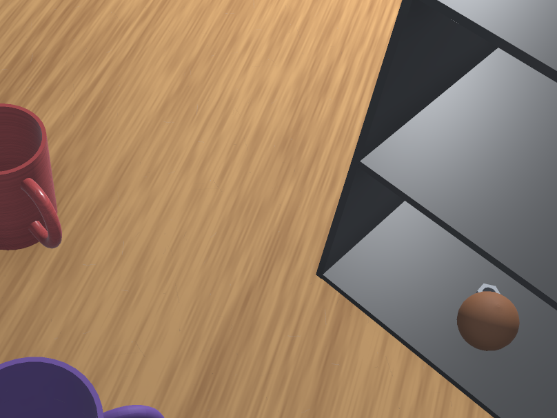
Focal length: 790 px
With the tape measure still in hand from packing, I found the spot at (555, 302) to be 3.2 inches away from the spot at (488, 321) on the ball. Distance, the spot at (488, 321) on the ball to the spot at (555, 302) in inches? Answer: 3.2
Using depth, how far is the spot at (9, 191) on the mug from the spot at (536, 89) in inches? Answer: 11.9
